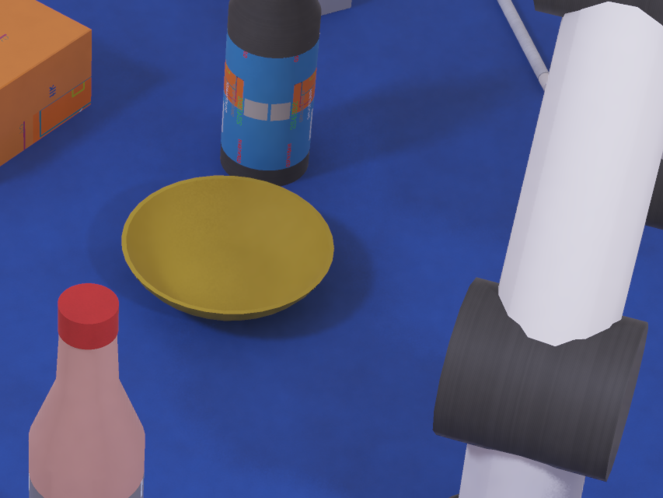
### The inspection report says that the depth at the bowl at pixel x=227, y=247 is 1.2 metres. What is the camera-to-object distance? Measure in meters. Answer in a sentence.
The distance between the lens and the bowl at pixel x=227, y=247 is 1.2 metres.

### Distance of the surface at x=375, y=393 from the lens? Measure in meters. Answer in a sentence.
Relative to the camera, the surface at x=375, y=393 sits at a depth of 1.13 metres.

